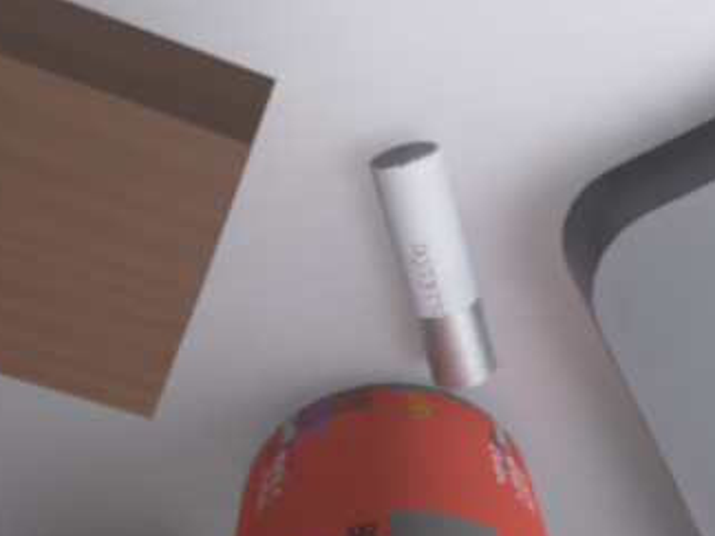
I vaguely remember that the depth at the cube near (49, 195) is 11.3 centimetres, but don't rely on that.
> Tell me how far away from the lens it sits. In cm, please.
It's 13.5 centimetres away.
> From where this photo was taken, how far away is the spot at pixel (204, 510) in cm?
Around 21.6 centimetres.
